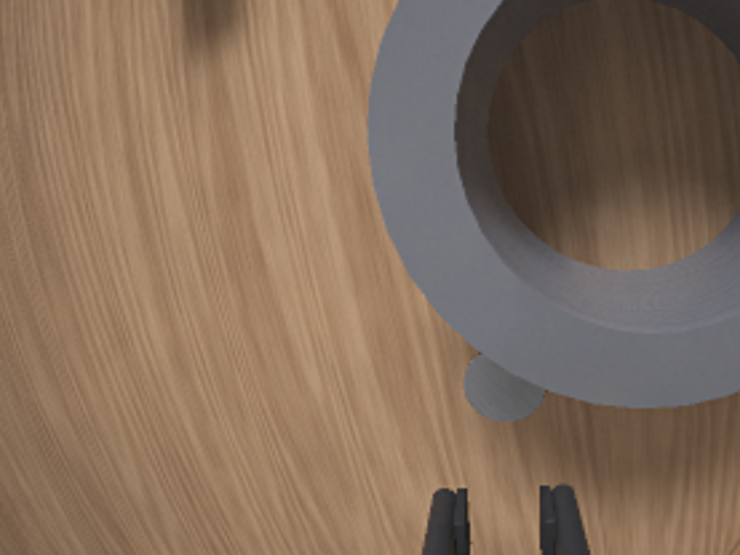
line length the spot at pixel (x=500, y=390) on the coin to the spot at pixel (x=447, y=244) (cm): 7.2
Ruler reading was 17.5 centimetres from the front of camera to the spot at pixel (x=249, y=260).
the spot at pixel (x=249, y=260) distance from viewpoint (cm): 17.5
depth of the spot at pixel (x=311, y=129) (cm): 15.6
